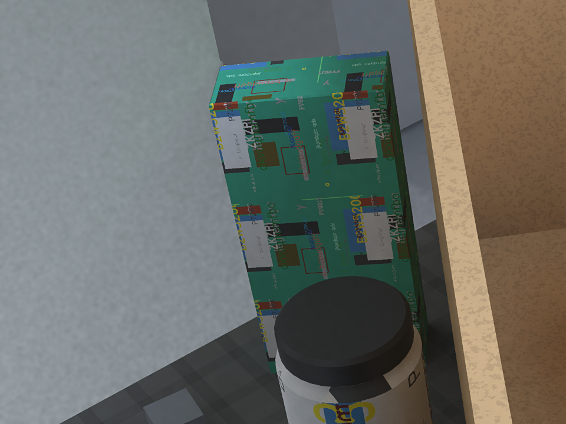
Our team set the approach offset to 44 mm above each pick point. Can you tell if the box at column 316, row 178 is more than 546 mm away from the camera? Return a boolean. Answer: true
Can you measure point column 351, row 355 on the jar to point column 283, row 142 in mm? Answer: 136 mm
